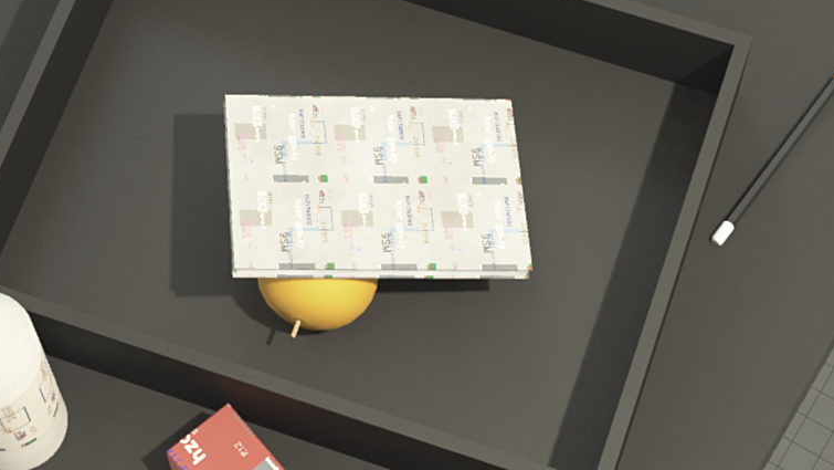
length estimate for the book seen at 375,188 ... 0.17m
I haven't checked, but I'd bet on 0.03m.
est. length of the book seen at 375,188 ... 0.17m
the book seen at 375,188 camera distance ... 1.45m
